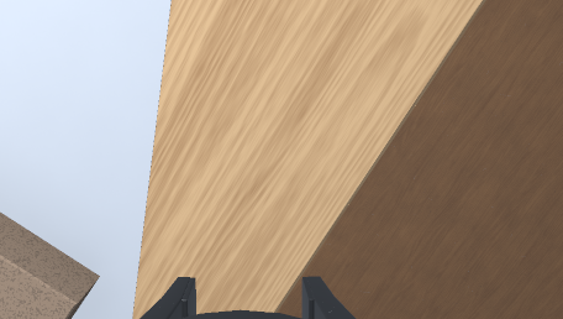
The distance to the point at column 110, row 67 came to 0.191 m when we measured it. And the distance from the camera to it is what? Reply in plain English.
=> Measured from the camera, the point at column 110, row 67 is 0.191 m away.
